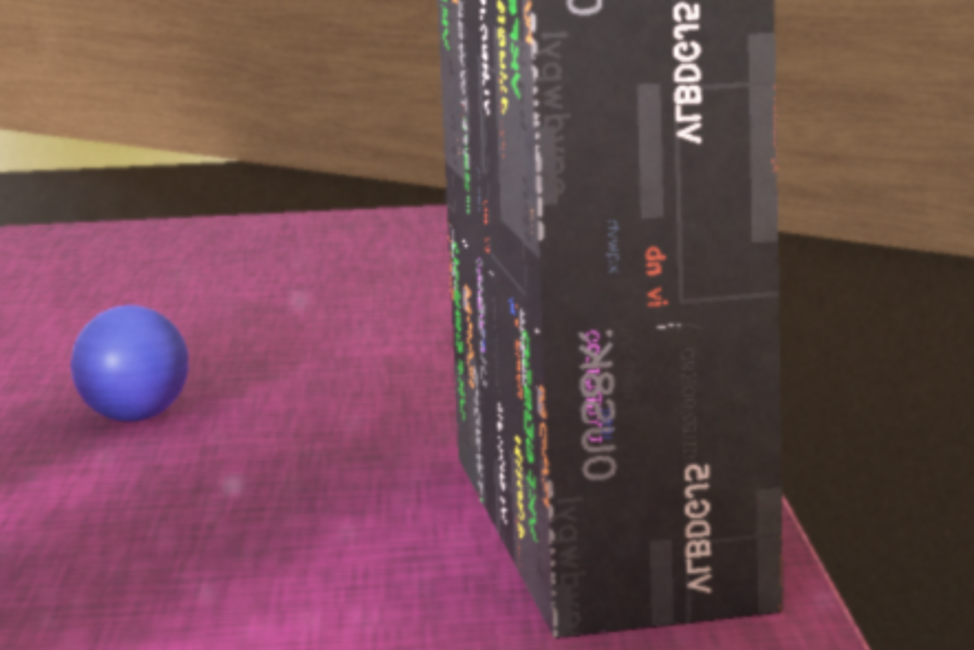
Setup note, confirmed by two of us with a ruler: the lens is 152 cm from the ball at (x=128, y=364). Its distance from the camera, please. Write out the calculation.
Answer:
Distance ≈ 152.0 cm, as given
There's nothing to calculate: the depth is 152.0 cm.
